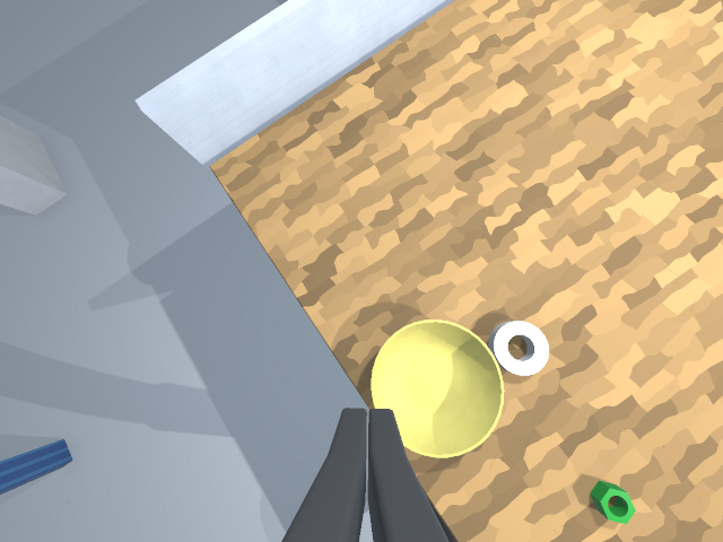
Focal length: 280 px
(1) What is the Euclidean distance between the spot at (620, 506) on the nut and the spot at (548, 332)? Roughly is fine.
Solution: Straight line: 0.2 metres.
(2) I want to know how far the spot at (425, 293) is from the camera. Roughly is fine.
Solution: I'd estimate 0.4 metres.
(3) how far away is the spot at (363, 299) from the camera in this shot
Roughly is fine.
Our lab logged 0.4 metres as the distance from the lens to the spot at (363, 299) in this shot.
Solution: The depth is 0.4 metres.
